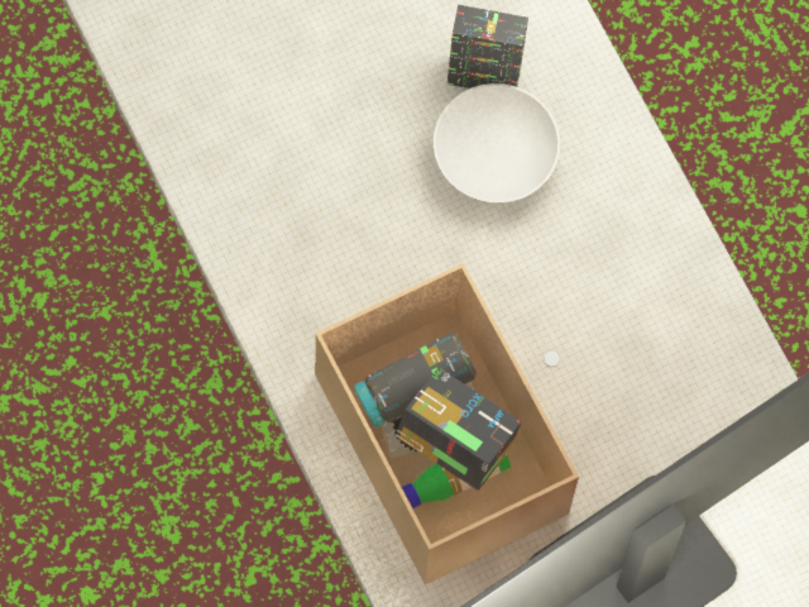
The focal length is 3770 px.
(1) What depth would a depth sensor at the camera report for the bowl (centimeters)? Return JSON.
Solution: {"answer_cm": 479}
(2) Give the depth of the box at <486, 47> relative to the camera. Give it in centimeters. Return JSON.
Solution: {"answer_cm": 467}
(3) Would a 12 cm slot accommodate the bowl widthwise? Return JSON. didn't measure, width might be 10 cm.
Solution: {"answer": false}
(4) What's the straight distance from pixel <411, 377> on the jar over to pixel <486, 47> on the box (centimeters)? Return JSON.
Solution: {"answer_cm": 43}
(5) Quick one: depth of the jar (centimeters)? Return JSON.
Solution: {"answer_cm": 456}
